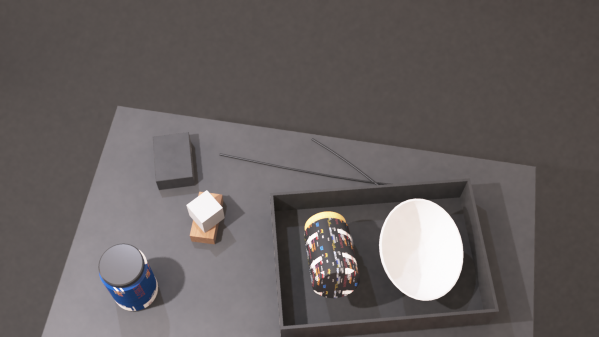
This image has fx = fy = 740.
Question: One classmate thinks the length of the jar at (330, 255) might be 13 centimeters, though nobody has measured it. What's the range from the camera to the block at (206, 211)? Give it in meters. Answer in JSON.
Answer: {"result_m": 1.36}

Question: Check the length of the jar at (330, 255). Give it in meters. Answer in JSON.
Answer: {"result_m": 0.15}

